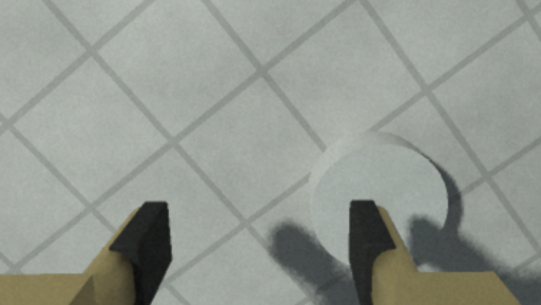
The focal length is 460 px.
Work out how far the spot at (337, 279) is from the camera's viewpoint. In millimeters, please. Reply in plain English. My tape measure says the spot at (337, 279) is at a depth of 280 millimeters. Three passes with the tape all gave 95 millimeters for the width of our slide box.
The camera is 280 millimeters from the spot at (337, 279).

